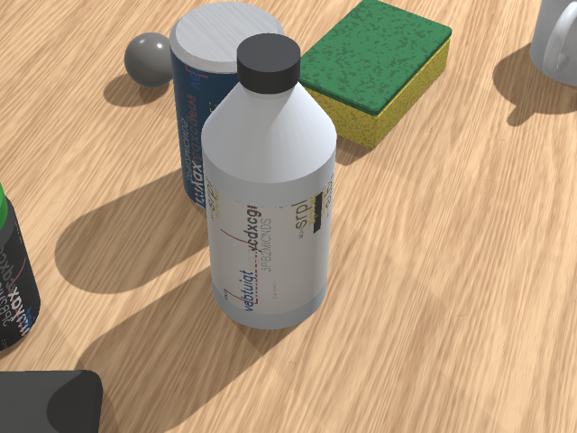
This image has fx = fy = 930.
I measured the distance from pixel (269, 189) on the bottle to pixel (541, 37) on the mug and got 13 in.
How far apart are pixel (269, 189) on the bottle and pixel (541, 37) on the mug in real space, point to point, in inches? 13 in
